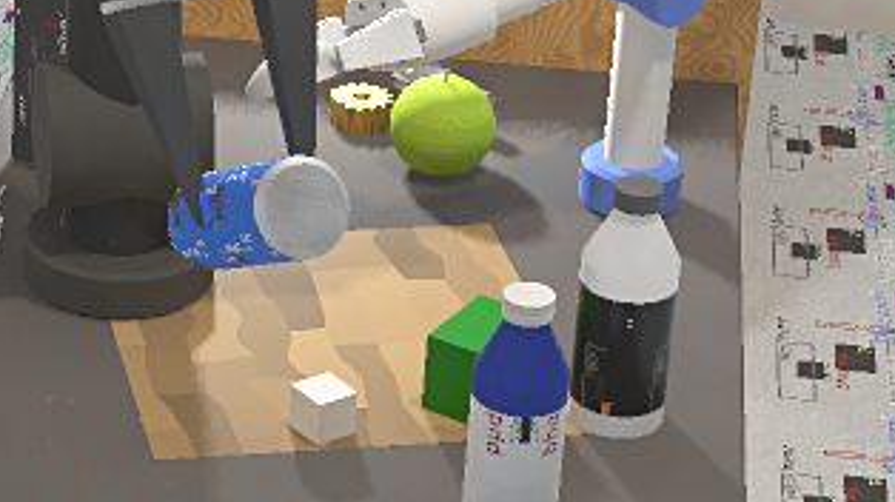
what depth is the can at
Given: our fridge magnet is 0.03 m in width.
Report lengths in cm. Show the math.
Actual size: about 5.1 cm
Edge pixels: (251, 166), (267, 265)
Size in pixels = sqrt((267 - 251)^2 + (265 - 166)^2) = 100 px
Focal length: about 3470 px
Distance = focal length * actual size / size in pixels = 3470 * 5.1 / 100 = 177.0 cm
